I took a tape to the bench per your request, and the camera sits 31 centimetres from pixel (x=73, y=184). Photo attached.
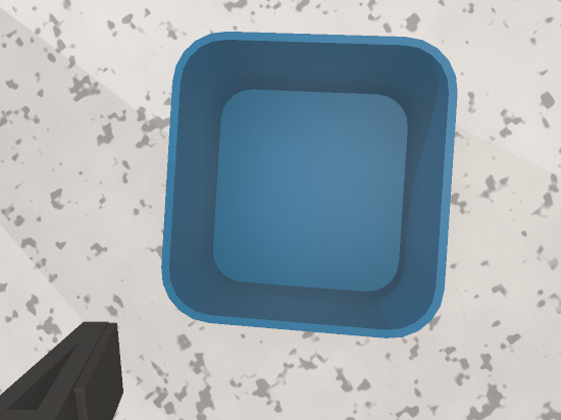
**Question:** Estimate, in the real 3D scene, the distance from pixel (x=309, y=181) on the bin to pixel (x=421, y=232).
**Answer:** 8.1 centimetres

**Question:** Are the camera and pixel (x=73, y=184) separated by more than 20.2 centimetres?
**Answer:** yes

